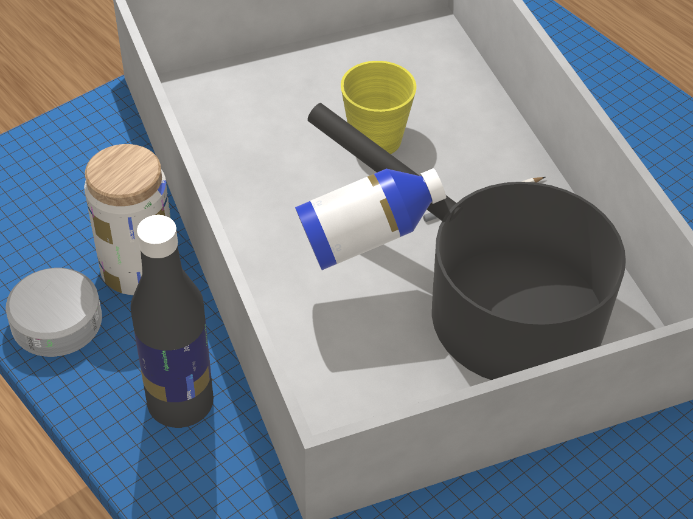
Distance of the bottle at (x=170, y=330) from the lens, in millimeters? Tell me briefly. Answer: Looks like 1057 mm.
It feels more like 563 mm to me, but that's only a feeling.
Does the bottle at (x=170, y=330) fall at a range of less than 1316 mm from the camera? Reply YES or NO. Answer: YES.
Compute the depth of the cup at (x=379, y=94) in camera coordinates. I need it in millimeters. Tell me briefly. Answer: 1393 mm, roughly.
